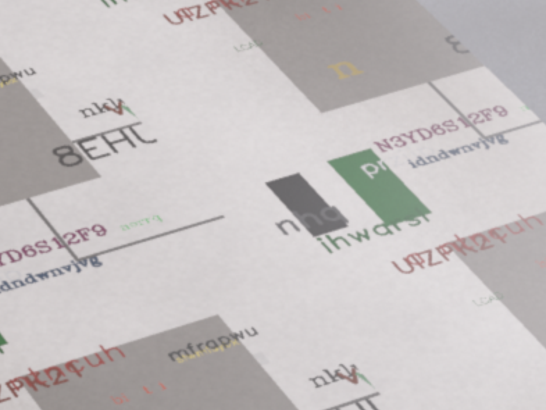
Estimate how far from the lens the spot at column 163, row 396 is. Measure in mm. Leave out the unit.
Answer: 330
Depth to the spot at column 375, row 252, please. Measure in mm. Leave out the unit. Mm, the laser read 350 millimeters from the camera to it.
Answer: 350
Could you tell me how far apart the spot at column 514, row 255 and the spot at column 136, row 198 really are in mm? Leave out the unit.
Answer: 41
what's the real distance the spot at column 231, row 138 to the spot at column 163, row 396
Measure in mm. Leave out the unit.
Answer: 44
